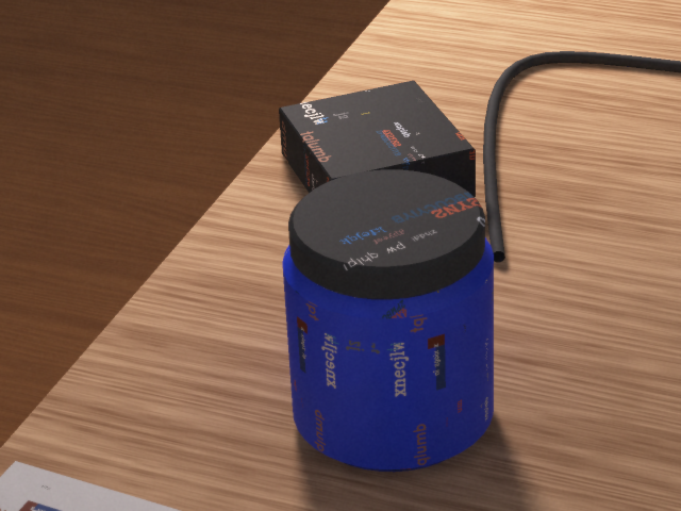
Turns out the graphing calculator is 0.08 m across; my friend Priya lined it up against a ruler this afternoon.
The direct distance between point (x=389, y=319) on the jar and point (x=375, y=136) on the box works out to 0.24 m.
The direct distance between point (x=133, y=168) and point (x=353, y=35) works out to 0.5 m.
